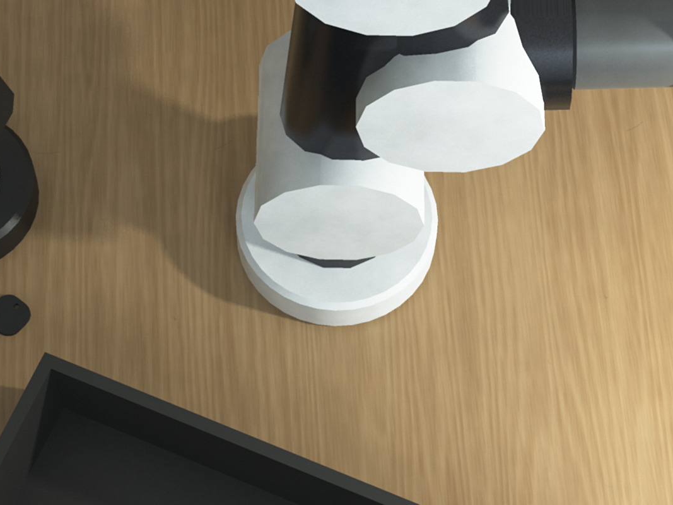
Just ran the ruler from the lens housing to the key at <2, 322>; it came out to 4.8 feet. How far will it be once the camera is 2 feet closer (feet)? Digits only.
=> 2.8
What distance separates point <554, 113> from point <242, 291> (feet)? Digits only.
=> 1
